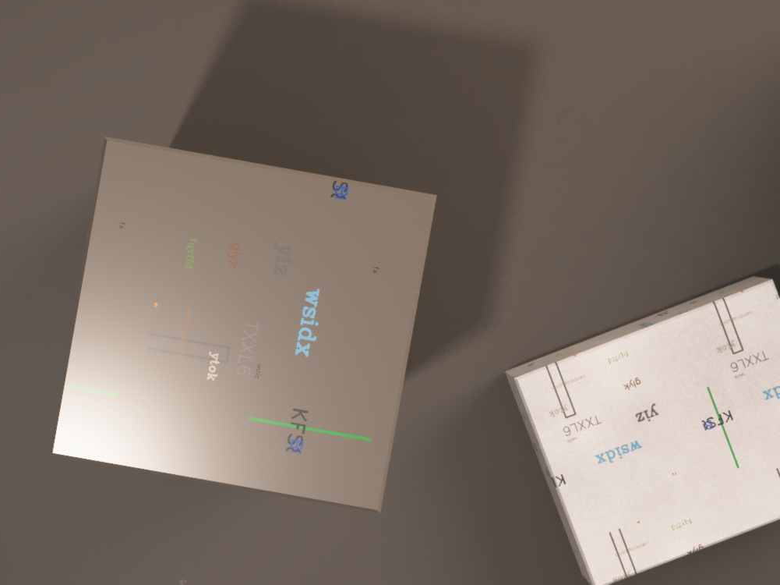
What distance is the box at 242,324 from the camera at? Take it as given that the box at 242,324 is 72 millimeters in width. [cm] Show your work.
Actual span ≈ 7.2 cm, as given
Opposite edges: (76, 295), (407, 354)
Apparent span = √((407 - 76)² + (354 - 295)²) = 336 px
Focal length ≈ 2020 px
Depth = focal length · actual span / apparent span = 2020 · 7.2 / 336 = 43.3 cm
